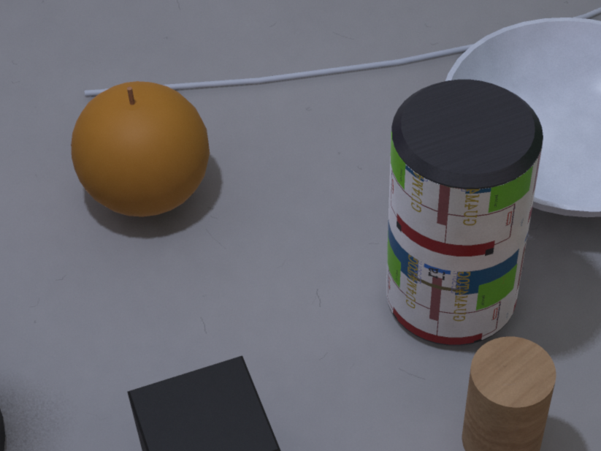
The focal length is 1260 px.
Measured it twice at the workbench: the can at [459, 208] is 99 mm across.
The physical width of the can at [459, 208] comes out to 99 mm.
